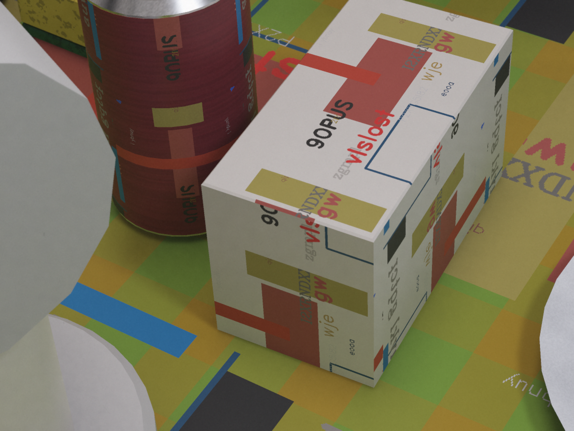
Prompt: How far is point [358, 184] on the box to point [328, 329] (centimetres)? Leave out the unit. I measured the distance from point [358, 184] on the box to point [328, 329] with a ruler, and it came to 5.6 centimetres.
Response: 5.6

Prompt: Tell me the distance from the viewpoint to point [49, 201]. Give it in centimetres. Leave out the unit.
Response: 36.4

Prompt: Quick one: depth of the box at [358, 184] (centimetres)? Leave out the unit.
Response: 49.7

